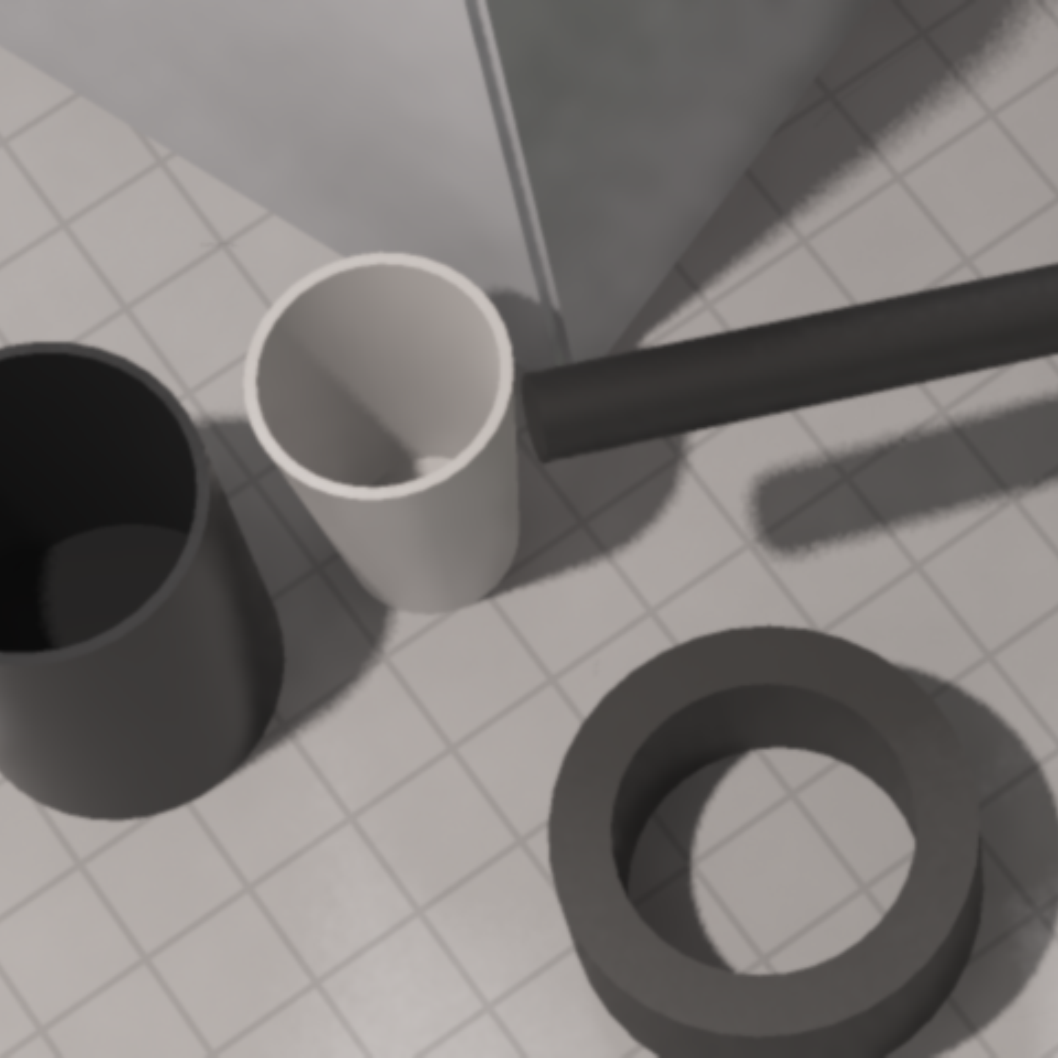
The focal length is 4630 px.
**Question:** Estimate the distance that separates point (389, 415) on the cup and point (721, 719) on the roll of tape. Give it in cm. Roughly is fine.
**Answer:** 12 cm

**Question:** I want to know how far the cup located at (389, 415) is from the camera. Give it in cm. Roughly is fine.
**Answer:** 121 cm

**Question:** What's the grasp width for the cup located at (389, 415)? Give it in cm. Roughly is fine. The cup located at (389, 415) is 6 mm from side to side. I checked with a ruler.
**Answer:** I think there's been a mix-up: it looks like 6 cm, not 6 mm.

